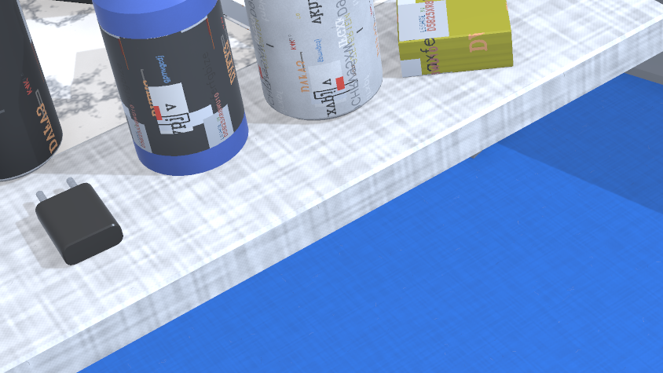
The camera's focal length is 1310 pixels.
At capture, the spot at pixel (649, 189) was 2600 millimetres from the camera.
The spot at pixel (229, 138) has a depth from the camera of 1011 millimetres.
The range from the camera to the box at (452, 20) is 1060 millimetres.
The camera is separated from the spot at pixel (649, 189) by 2600 millimetres.
